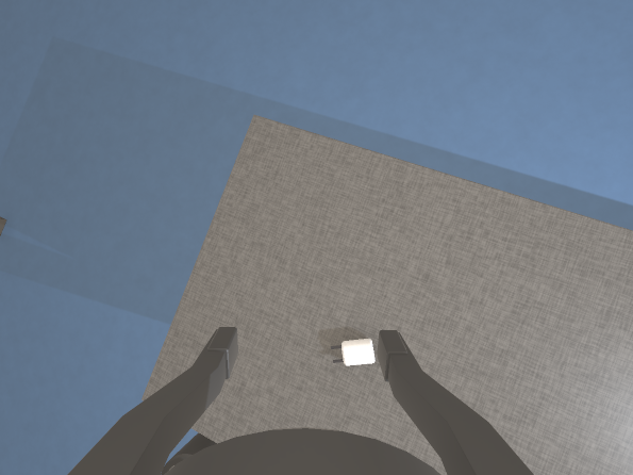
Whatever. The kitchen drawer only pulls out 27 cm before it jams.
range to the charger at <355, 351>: 43 cm
